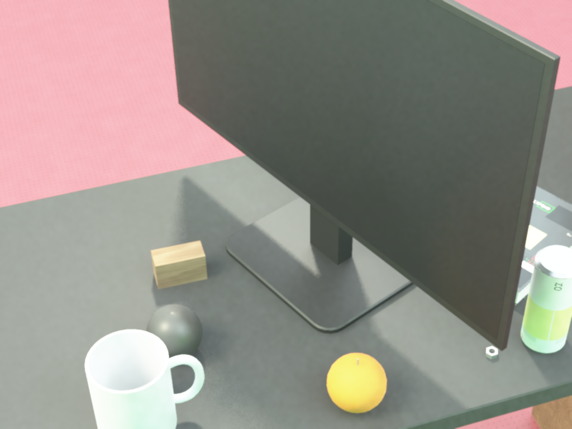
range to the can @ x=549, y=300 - 47.4 inches.
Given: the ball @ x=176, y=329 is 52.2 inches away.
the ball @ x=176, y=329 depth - 52.2 inches.
